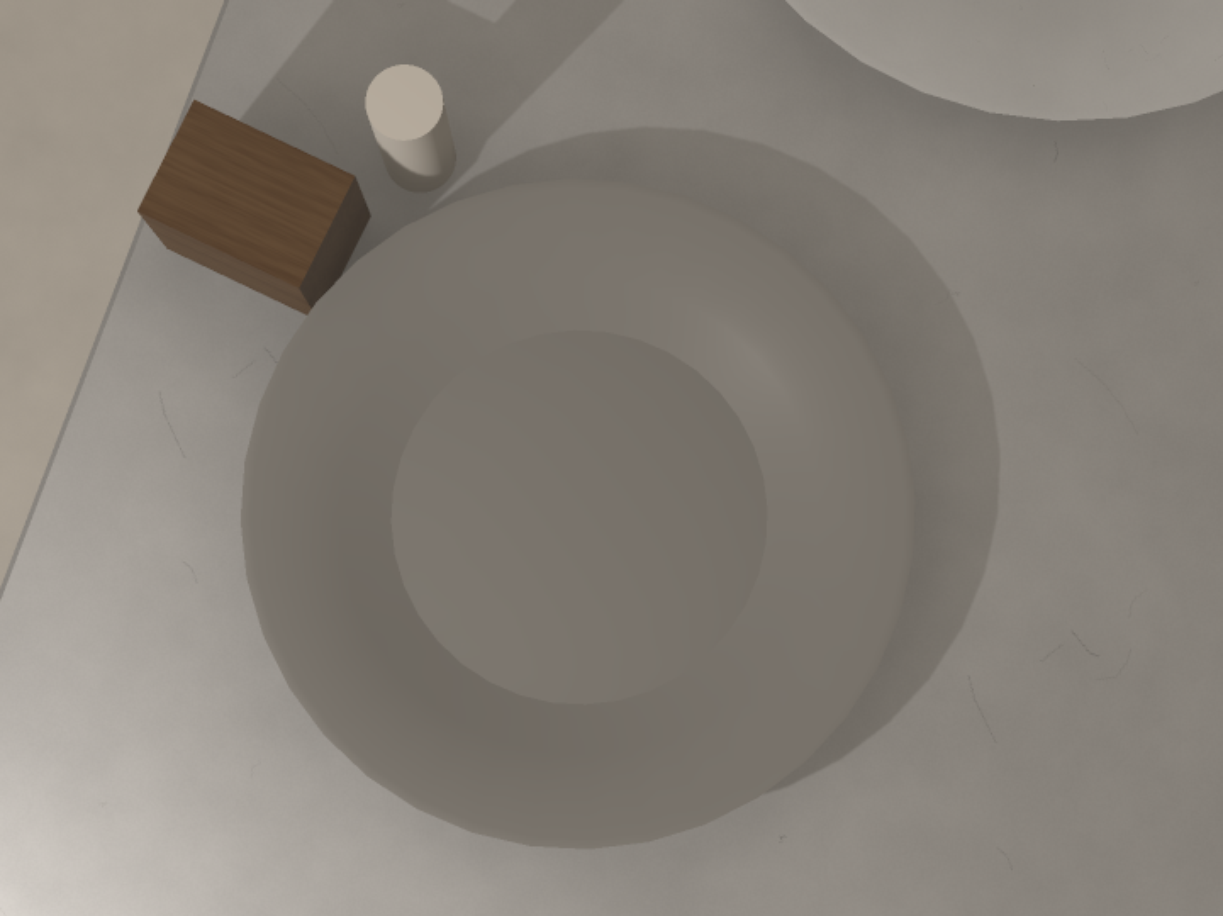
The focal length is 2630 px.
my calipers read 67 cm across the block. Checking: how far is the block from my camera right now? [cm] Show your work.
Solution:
67 cm can't be right, so I'll go by the picture.
Actual size ~ 6.7 cm
Endpoints: (161, 164), (349, 254)
Size in pixels = sqrt((349 - 161)**2 + (254 - 164)**2) = 208 px
Distance from the camera = focal length * actual size / size in pixels = 2630 * 6.7 / 208 = 84.7 cm
